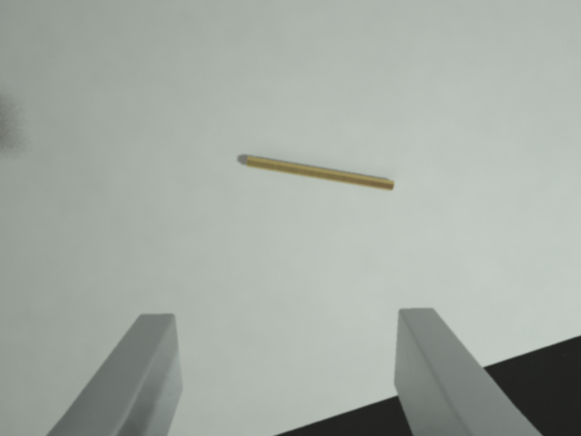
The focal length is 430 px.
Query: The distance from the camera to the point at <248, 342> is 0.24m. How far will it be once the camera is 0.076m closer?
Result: 0.164m.
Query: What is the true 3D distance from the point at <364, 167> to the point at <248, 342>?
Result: 0.117m.
